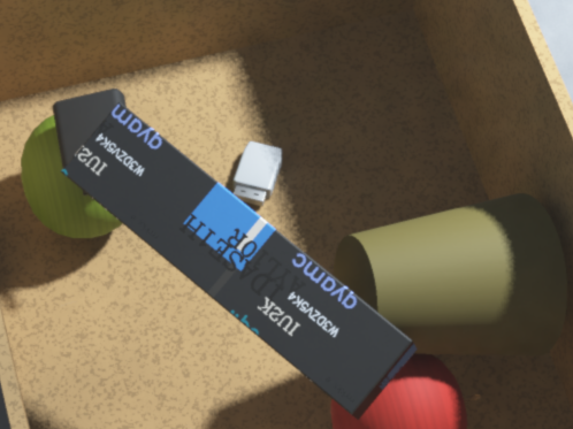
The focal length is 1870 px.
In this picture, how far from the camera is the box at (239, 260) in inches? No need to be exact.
35 inches.
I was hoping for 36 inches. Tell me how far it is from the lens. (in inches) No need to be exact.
35 inches.
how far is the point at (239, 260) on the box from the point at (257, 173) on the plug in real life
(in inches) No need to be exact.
8 inches.
